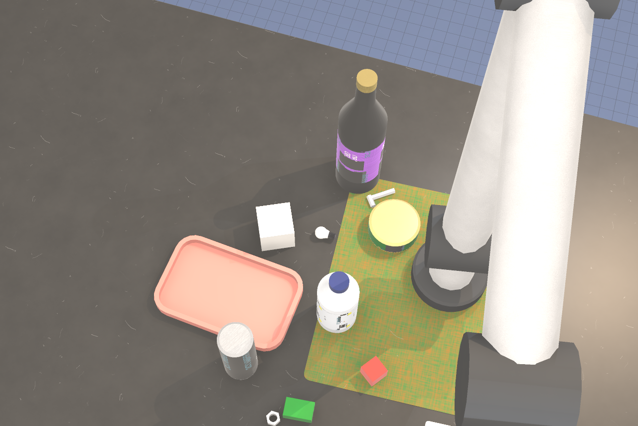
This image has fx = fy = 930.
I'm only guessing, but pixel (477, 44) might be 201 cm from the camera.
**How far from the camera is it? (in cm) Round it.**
248 cm

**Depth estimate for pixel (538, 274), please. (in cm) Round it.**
84 cm

